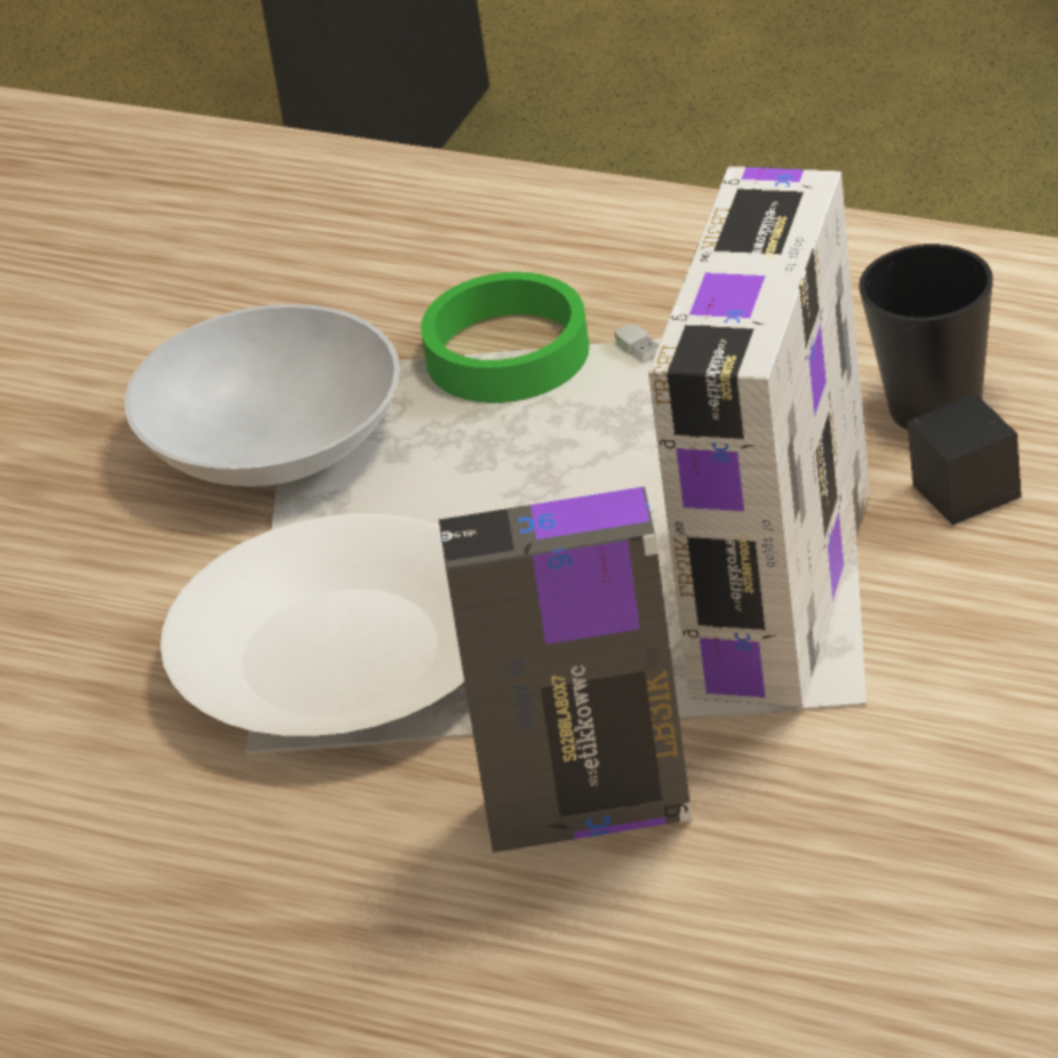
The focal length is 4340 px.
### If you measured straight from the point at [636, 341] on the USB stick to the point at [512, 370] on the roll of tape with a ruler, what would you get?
About 8 cm.

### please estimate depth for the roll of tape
Around 235 cm.

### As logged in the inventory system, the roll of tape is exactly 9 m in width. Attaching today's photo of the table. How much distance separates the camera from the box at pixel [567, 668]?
That's 201 cm.

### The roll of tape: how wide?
It looks closer to 9 cm, so I'd double-check that 9 m.

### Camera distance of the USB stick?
The USB stick sits about 238 cm away.

